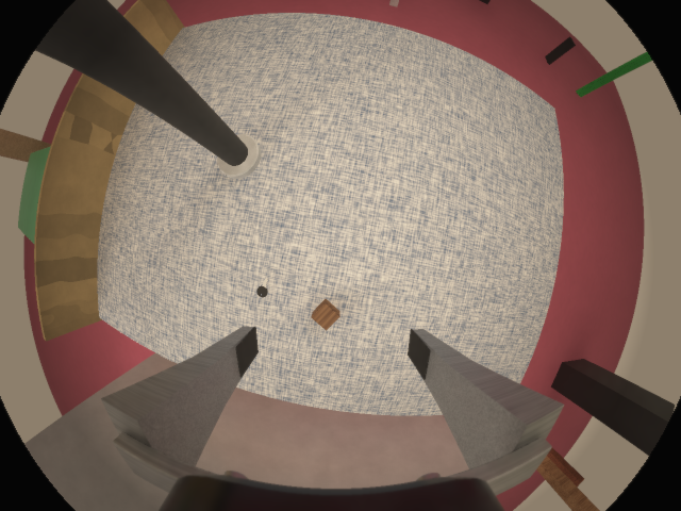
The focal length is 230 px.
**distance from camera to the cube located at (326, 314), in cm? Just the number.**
38.4

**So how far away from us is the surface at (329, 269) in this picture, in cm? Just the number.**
41.6

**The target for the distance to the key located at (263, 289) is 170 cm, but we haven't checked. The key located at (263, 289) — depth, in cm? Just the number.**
41.1

